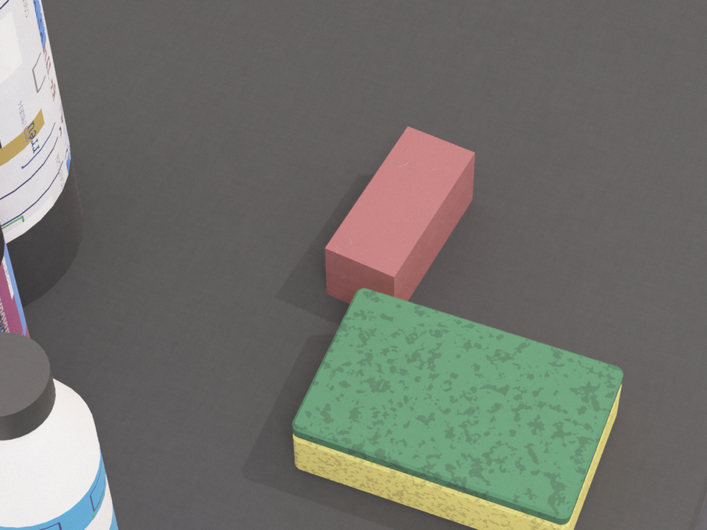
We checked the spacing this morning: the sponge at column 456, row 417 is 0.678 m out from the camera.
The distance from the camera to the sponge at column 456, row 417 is 0.678 m.
